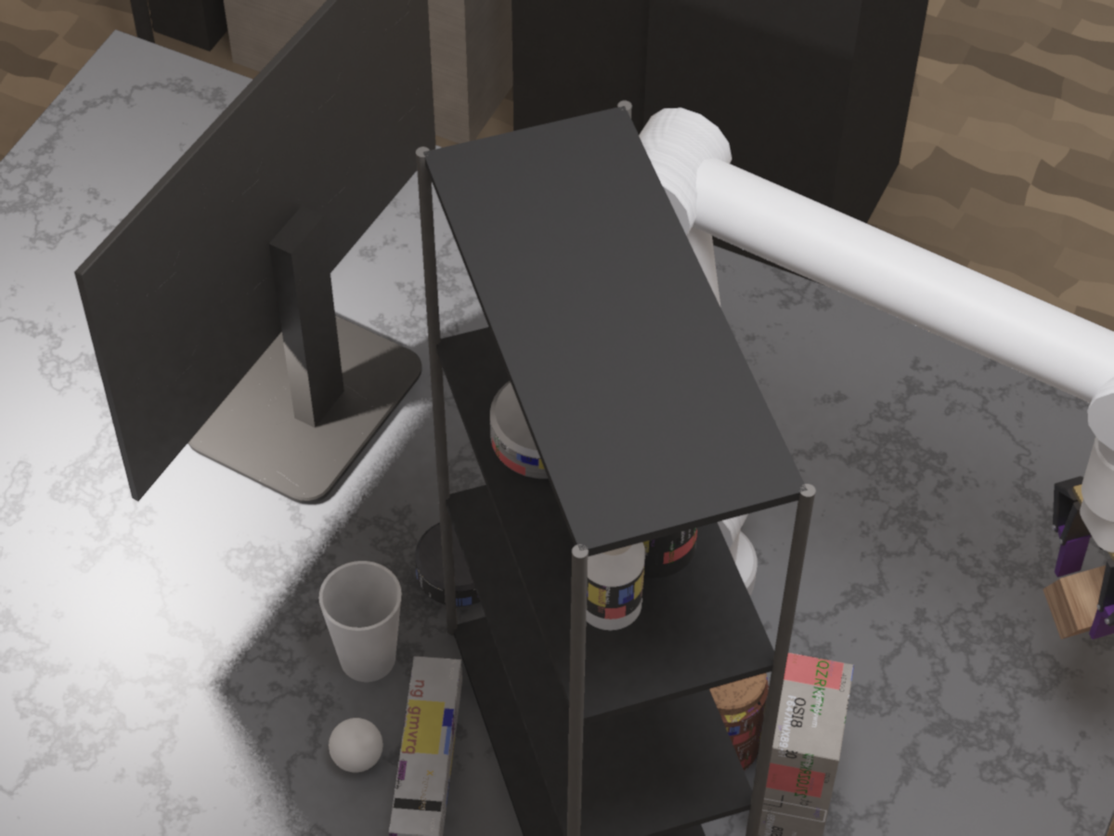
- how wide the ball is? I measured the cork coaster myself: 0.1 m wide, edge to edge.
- 0.05 m.
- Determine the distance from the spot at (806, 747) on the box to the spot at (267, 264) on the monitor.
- 0.67 m.
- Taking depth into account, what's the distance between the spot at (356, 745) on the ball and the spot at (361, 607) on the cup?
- 0.15 m.
